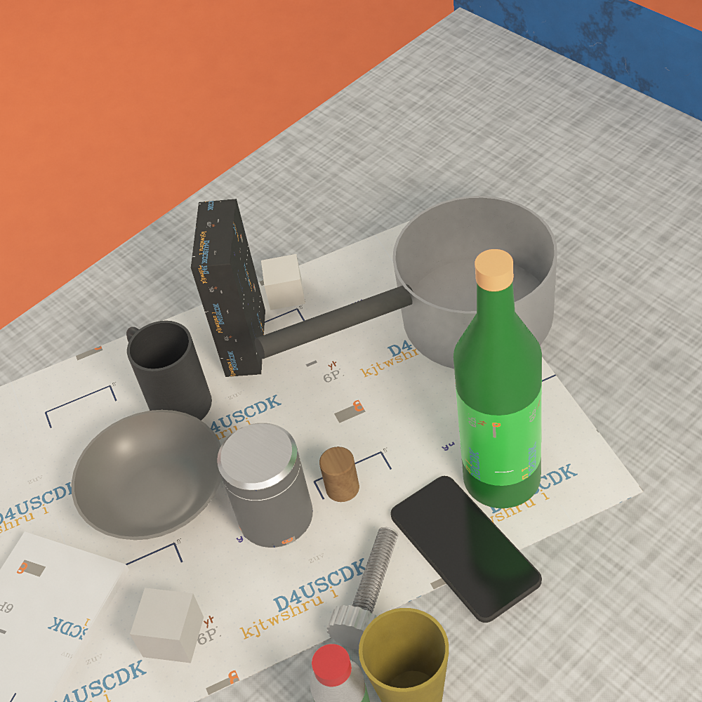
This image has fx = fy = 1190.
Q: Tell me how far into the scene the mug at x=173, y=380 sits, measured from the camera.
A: 1193 millimetres
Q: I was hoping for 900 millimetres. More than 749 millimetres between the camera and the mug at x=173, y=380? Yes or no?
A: yes
